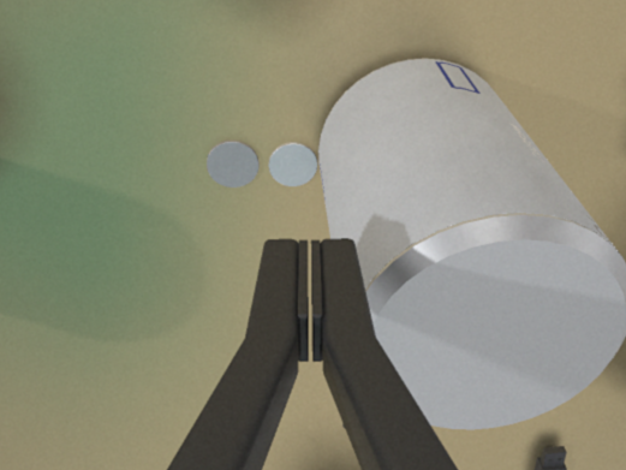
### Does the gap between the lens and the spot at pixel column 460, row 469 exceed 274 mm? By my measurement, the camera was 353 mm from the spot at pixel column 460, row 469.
Yes

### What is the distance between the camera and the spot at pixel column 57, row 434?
315 mm from the camera.

